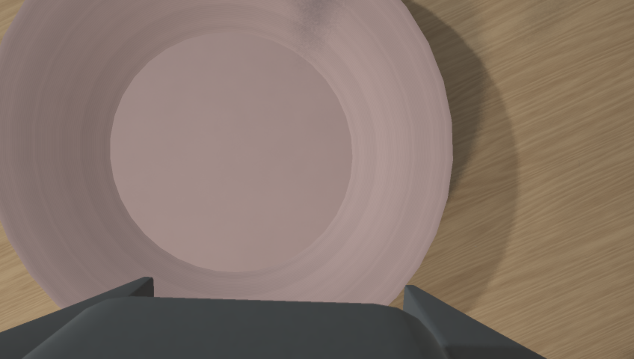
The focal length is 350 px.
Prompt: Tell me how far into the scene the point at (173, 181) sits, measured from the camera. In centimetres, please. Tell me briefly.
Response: The point at (173, 181) sits 18.8 centimetres from the camera.

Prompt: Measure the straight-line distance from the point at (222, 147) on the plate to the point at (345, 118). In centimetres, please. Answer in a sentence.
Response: The point at (222, 147) on the plate and the point at (345, 118) are 6.7 centimetres apart.

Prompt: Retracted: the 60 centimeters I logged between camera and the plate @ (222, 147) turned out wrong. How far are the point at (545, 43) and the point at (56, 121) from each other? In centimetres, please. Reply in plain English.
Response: Straight-line distance, the point at (545, 43) to the point at (56, 121): 25.9 centimetres.

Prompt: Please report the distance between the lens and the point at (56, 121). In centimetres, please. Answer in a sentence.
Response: The point at (56, 121) has a depth from the camera of 17.2 centimetres.

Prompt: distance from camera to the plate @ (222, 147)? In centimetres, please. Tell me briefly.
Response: The plate @ (222, 147) is at a depth of 18.7 centimetres.

